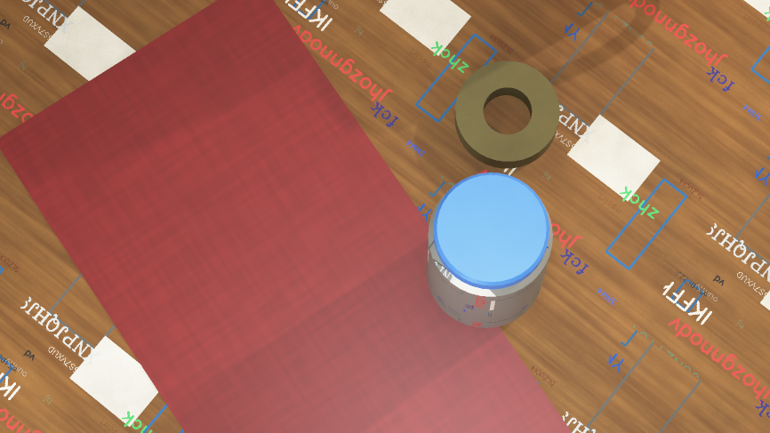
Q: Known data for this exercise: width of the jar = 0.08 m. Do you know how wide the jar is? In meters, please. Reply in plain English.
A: I'll go with the given 0.08 m.
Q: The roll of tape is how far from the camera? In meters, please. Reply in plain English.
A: 1.89 m from the camera.
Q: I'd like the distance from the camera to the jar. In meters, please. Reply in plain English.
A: The camera is 1.74 m from the jar.
